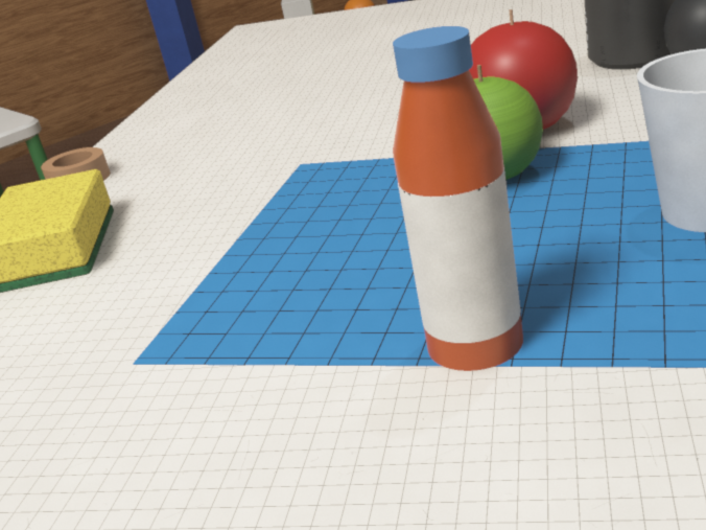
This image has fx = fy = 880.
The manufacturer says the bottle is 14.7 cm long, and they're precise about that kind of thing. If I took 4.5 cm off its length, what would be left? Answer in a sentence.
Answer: Going by the figure you gave, it's 10.2 cm.
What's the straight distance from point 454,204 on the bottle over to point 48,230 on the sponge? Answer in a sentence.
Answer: A string stretched from point 454,204 on the bottle to point 48,230 on the sponge would measure 29.8 cm.
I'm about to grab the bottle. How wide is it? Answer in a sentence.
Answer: The bottle has a width of 4.4 cm.
